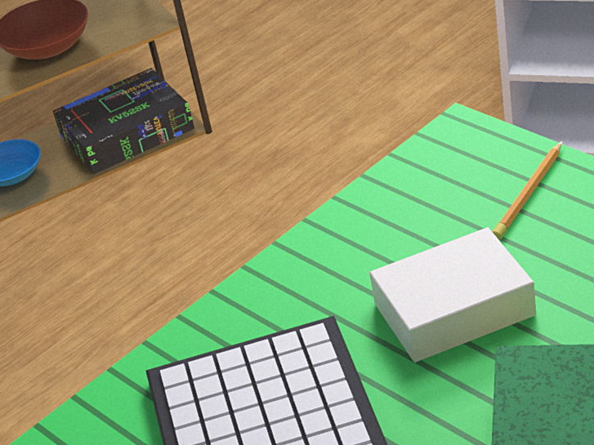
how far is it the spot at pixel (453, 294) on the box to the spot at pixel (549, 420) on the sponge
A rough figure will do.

roughly 13 cm

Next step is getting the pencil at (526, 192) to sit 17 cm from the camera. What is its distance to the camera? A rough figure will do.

roughly 102 cm

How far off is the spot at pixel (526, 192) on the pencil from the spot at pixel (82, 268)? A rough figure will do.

roughly 146 cm

